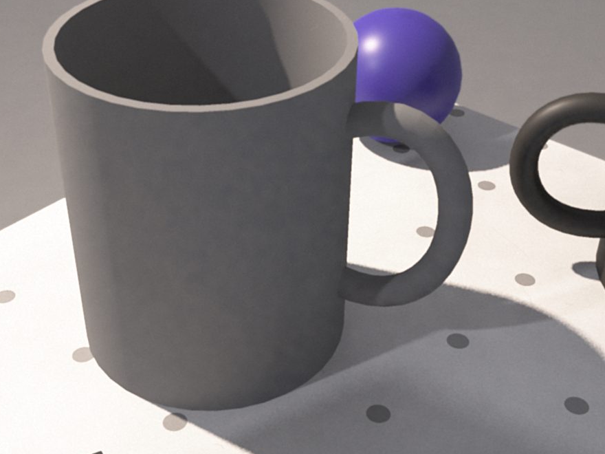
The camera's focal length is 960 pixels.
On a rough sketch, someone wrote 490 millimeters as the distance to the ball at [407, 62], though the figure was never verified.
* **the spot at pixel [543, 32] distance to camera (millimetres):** 2727
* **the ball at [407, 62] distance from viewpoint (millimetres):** 379
